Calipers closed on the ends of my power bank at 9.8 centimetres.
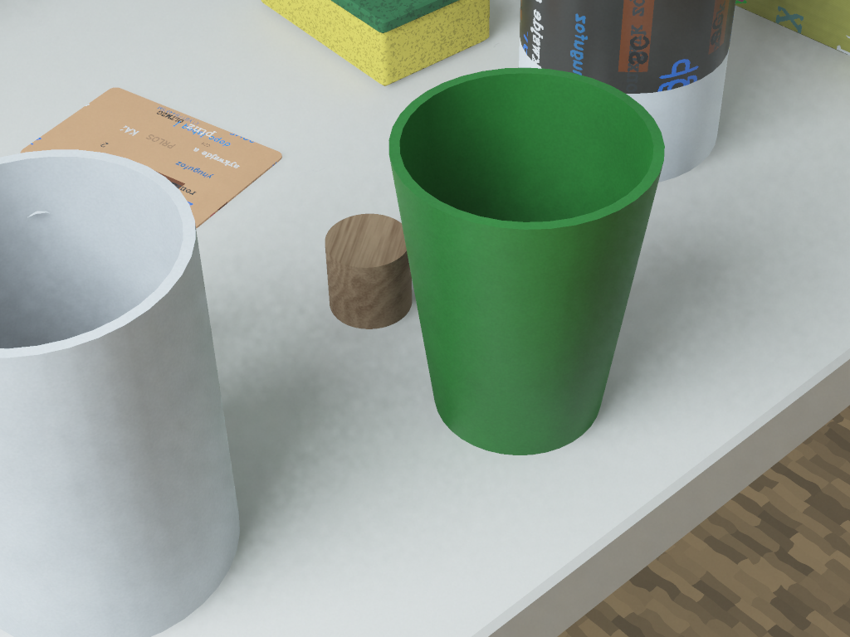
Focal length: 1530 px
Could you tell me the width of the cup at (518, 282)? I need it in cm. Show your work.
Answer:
Depth ≈ 42.0 cm
Opposite edges: (402, 229), (630, 287)
Apparent size = √((630 - 402)² + (287 - 229)²) = 235 px
Physical size = depth × apparent size / focal length = 42.0 × 235 / 1530 = 6.5 cm
